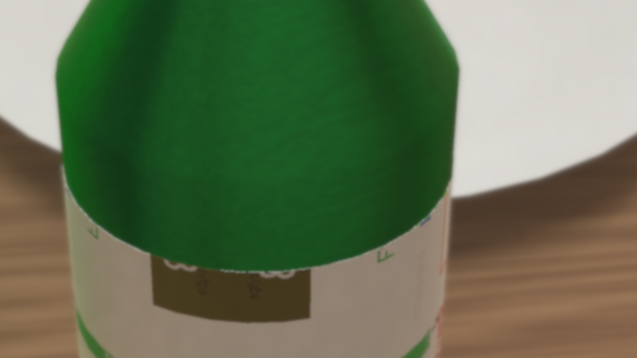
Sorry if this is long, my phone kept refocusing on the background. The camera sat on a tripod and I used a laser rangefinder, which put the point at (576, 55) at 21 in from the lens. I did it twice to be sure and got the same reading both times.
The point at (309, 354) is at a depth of 11 in.
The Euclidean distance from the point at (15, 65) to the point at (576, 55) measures 7 in.
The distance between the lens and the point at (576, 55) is 21 in.
